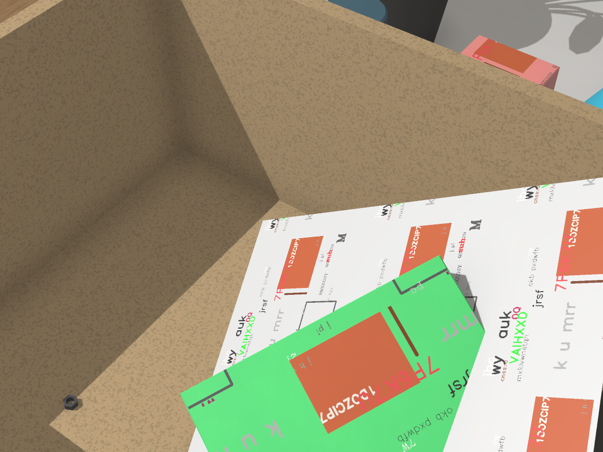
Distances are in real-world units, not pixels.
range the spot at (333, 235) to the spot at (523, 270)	16.3 cm
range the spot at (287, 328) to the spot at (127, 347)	15 cm
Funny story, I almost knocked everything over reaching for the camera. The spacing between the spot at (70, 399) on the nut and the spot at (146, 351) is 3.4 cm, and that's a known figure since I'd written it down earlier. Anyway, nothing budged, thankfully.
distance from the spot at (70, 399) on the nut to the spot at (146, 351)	3.4 cm
